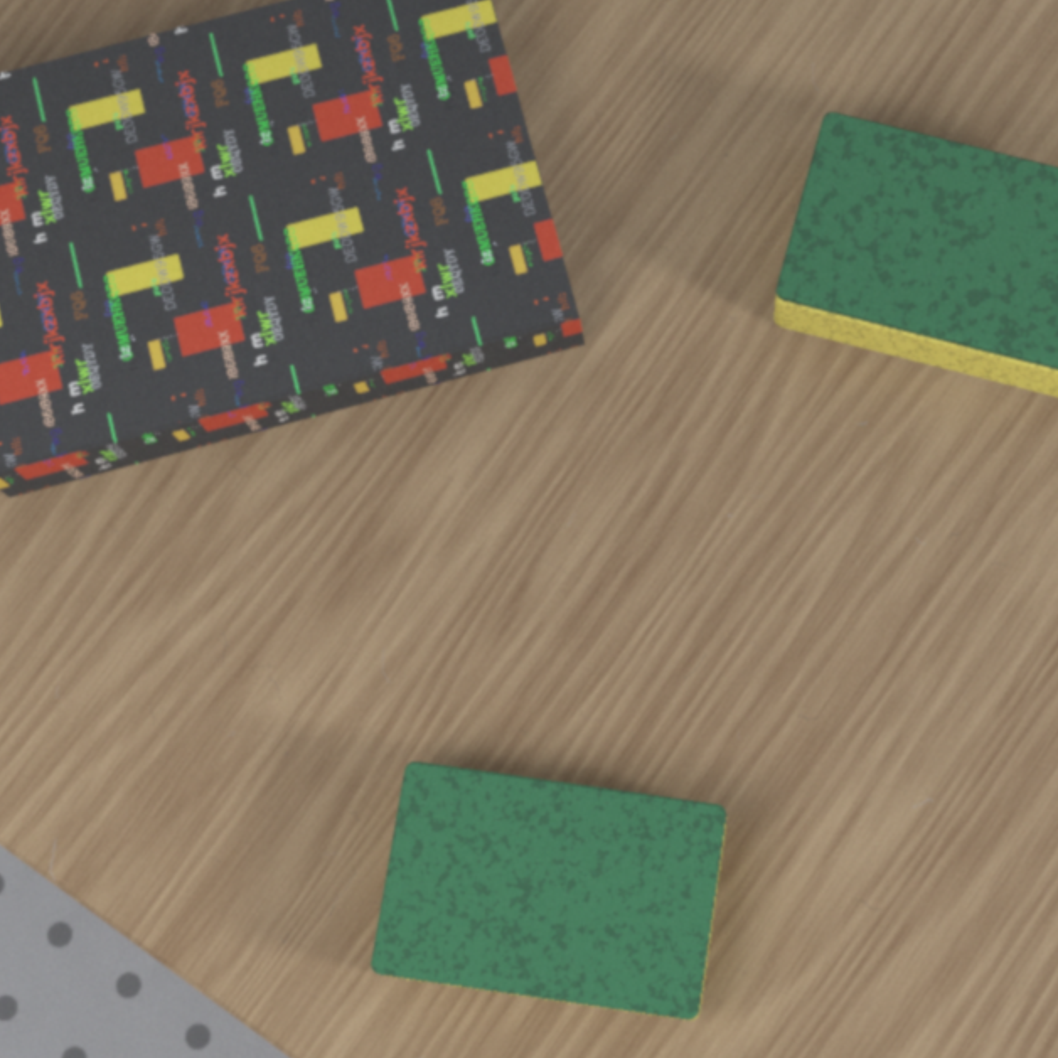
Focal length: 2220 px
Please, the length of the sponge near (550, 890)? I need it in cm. Roughly 10.9cm.
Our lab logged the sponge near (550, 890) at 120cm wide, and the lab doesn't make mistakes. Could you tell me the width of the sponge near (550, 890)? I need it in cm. 120cm can't be right. It looks like about 7cm.
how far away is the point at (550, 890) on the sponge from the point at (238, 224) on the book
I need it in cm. Roughly 25.9cm in a straight line.
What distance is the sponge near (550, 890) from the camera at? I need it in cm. 73.7cm, roughly.
